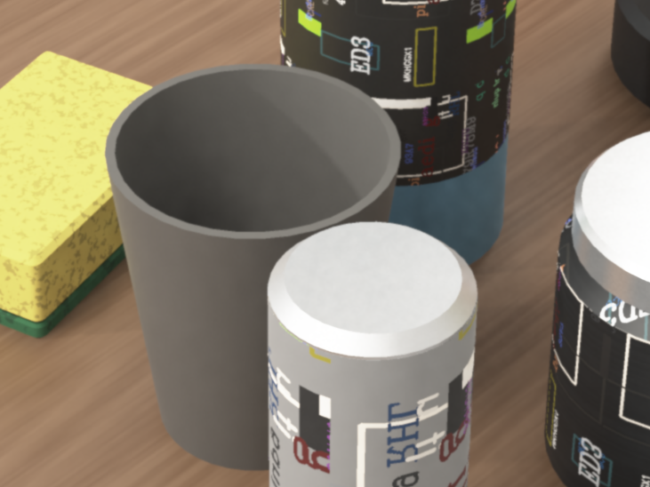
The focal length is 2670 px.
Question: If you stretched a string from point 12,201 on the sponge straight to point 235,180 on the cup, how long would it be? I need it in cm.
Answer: 8.3

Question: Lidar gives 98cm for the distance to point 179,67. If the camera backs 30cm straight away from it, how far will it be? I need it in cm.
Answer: 128

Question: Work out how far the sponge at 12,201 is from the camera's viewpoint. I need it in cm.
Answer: 86.2

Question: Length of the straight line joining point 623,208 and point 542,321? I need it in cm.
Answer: 11.9

